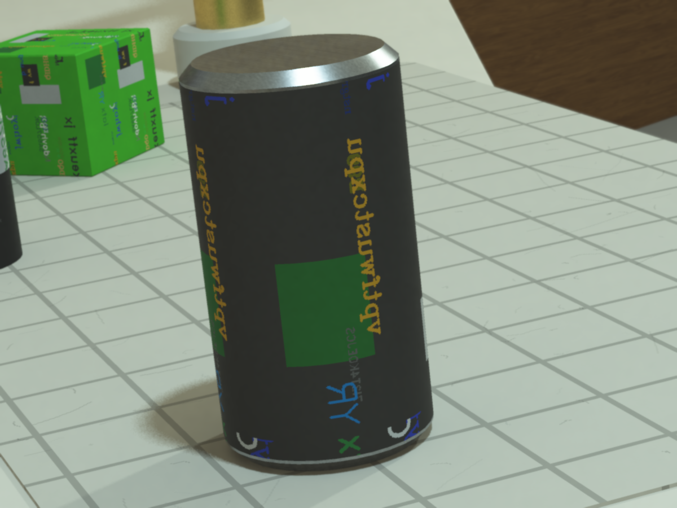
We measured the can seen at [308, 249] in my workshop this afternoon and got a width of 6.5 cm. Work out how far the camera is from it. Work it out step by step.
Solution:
True size = 6.5 cm (from the question)
Edges: (202, 264), (417, 242)
Size in pixels = √((417 − 202)² + (264 − 242)²) = 216 px
Focal length ≈ 1980 px
Depth = focal length × true size / size in pixels = 1980 × 6.5 / 216 = 59.6 cm
